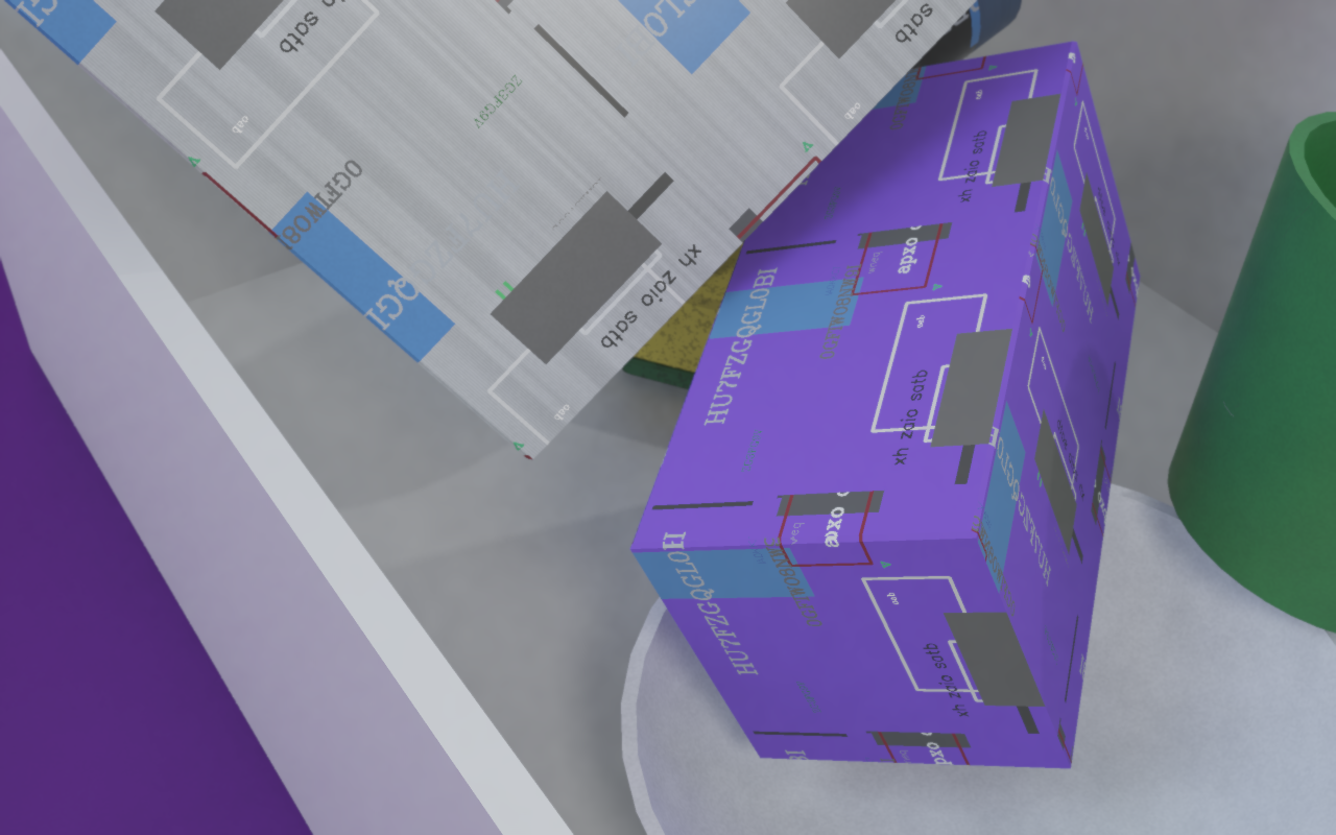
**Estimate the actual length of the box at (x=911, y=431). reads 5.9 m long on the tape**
Roughly 5.9 inches. The 5.9 m figure must have the wrong number or unit.

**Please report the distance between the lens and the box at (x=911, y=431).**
11.2 inches

